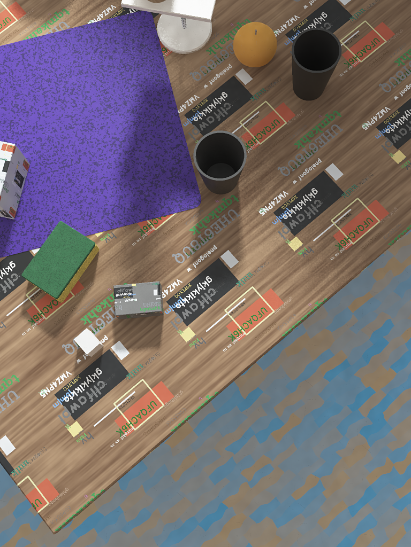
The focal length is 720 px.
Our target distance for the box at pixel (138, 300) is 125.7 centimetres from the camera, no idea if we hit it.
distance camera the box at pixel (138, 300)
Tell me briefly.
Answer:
Somewhere near 96.1 centimetres.
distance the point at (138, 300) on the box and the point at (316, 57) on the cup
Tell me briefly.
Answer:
Straight line: 42.2 centimetres.
